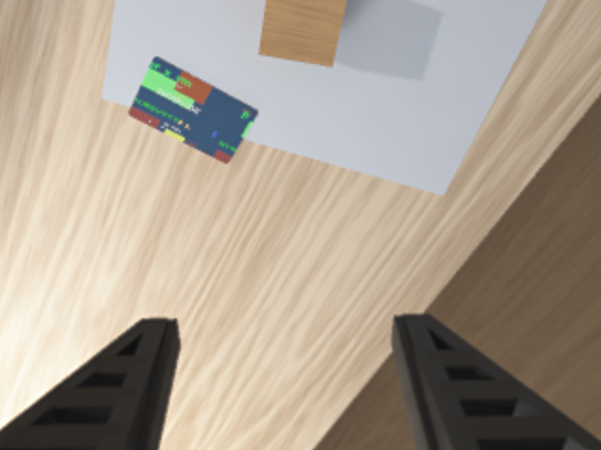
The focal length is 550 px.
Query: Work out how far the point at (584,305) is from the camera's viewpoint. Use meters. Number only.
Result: 1.505
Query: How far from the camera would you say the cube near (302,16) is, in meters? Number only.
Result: 0.324
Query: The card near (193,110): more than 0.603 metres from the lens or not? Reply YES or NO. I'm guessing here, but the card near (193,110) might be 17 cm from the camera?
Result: NO
